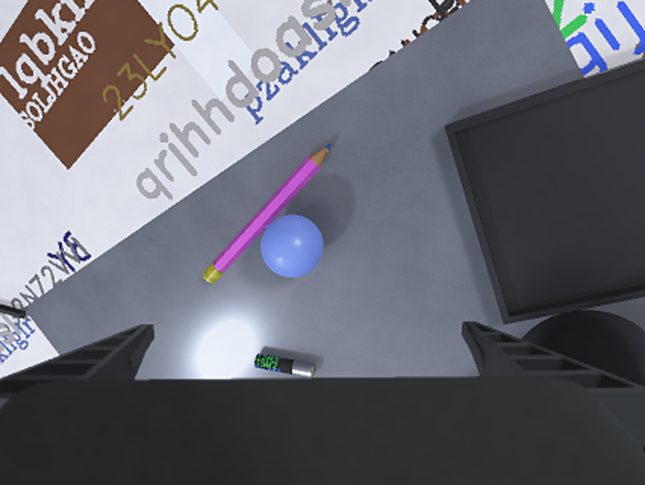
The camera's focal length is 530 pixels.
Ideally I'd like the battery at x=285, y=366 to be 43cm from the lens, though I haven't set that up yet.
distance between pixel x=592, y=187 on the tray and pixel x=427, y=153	9.2cm
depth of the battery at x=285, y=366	38.3cm
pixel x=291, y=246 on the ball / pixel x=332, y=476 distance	25cm
